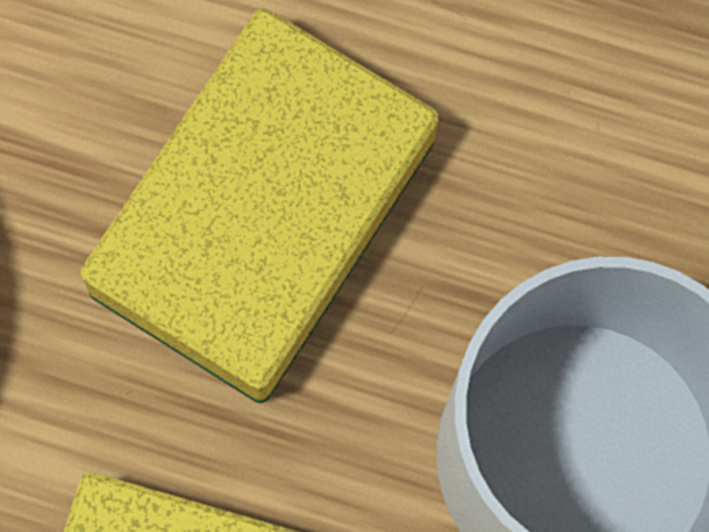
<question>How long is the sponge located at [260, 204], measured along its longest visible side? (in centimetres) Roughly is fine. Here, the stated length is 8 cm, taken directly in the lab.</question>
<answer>8 cm</answer>
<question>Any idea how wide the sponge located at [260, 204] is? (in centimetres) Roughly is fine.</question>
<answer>5 cm</answer>
